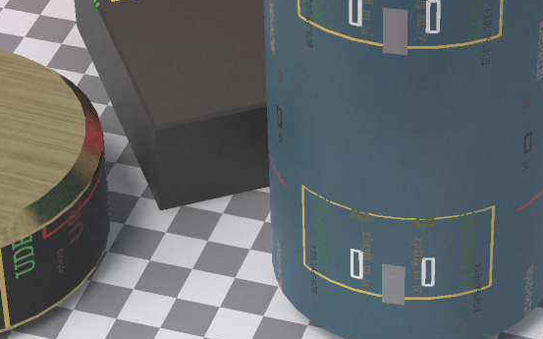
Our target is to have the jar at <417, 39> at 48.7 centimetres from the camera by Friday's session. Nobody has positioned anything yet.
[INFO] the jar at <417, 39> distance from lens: 53.3 centimetres
